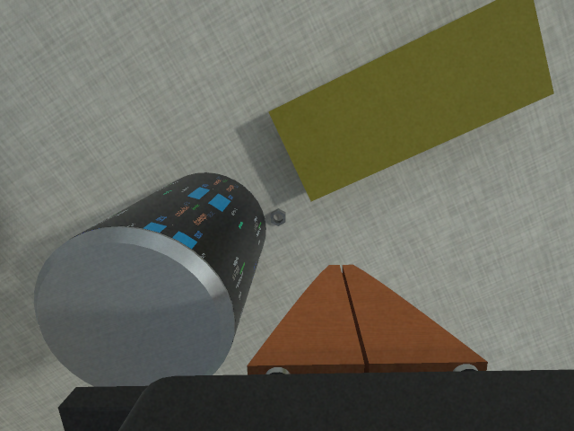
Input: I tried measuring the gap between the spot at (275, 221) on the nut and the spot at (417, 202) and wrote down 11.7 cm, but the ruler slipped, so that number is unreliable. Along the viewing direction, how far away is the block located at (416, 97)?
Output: 17.1 cm
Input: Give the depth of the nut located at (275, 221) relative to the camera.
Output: 22.3 cm
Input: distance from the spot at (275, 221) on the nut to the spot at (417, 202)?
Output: 9.5 cm
